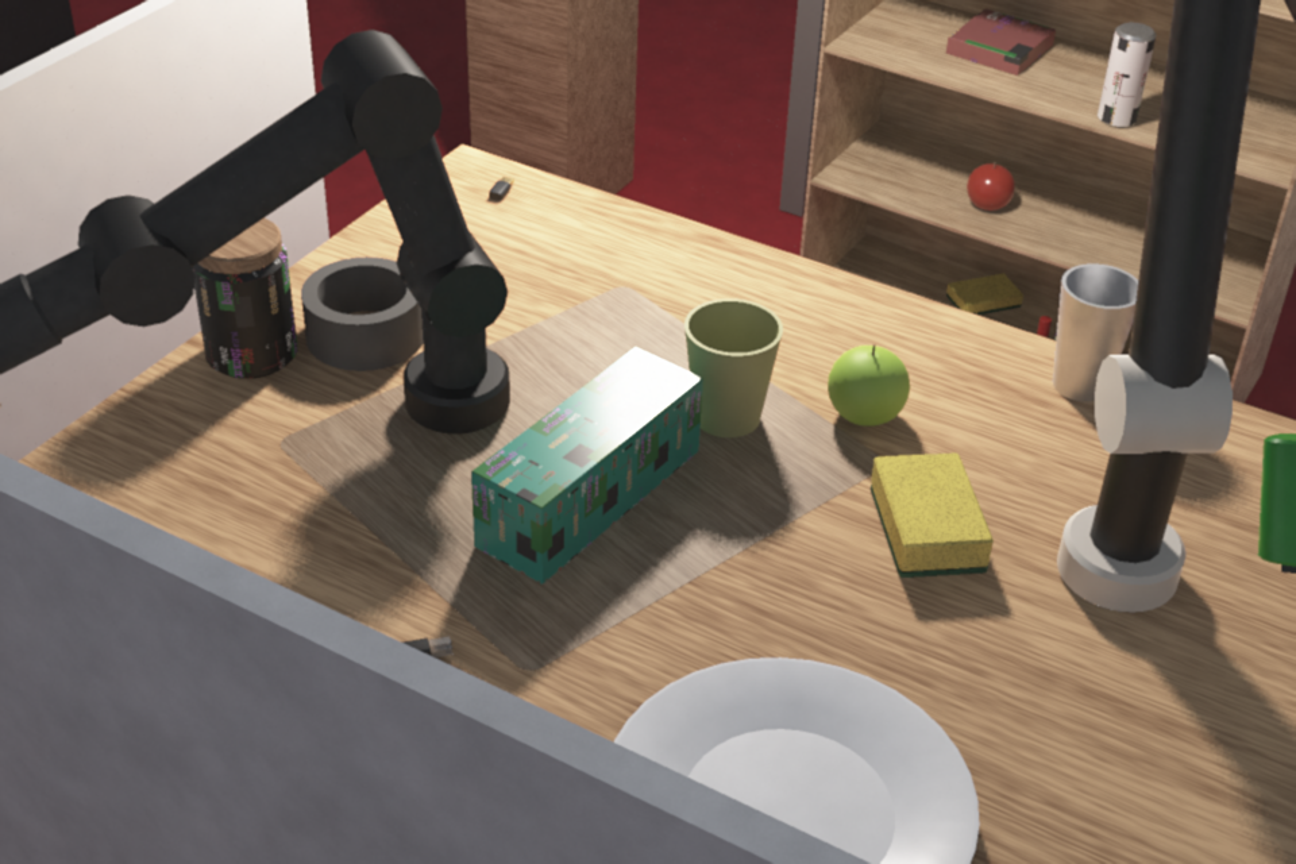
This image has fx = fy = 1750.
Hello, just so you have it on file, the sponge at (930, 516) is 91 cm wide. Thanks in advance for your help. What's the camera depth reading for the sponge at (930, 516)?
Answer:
130 cm
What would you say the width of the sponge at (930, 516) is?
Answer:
That 91 cm doesn't fit this picture. I'd estimate 7 cm.
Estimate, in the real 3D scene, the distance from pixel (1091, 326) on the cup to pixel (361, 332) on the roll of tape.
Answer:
60 cm
